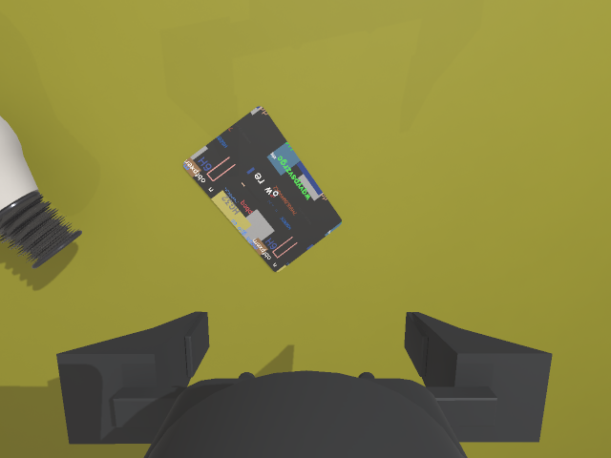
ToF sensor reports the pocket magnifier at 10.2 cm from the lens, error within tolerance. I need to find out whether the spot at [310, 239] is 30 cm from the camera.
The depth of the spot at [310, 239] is 21.7 cm.
